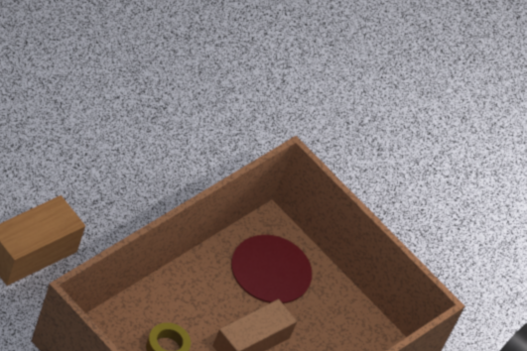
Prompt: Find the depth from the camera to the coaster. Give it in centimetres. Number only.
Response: 362

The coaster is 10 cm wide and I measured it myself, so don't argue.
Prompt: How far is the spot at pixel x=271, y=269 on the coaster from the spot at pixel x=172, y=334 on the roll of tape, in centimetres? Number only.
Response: 17

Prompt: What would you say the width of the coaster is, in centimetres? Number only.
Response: 10

